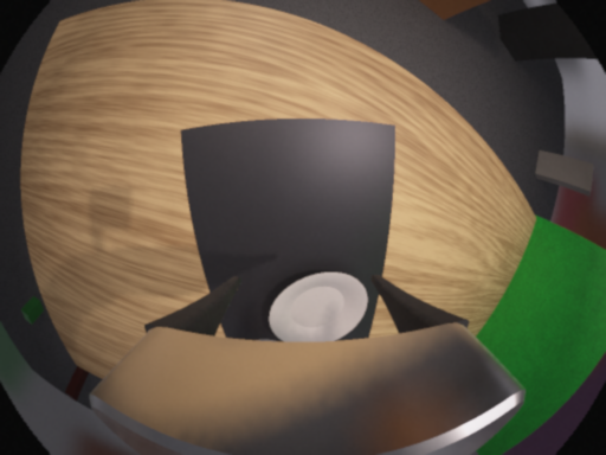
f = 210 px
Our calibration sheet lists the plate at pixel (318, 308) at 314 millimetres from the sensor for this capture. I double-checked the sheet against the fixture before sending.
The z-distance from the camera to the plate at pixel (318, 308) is 314 millimetres.
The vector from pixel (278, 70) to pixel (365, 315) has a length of 400 millimetres.
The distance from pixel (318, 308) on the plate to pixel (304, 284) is 63 millimetres.
